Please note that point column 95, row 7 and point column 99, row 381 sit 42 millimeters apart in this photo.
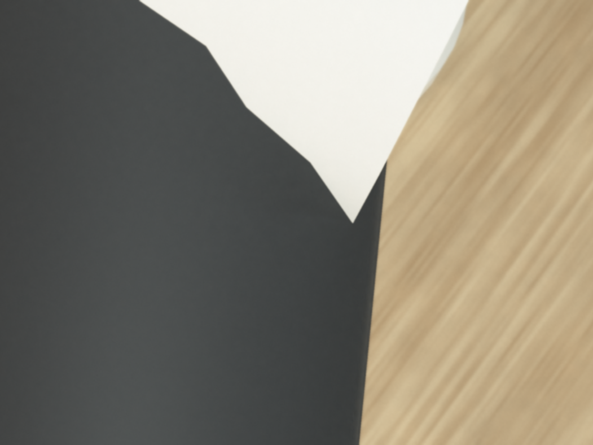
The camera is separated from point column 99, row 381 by 140 millimeters.
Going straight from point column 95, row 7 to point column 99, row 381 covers 42 millimeters.
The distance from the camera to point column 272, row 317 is 145 millimeters.
